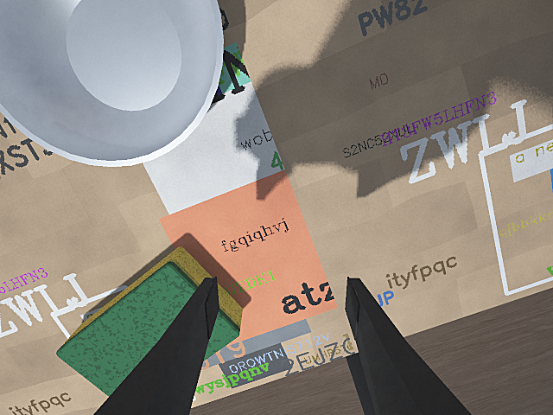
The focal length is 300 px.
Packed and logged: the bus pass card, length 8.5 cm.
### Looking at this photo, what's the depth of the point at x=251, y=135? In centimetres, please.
approximately 18.4 cm

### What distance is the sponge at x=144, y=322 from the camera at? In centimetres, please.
approximately 18.7 cm

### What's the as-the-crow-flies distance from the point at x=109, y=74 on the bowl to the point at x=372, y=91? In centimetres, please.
approximately 15.1 cm

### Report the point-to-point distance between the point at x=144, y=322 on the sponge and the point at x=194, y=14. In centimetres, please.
approximately 17.6 cm

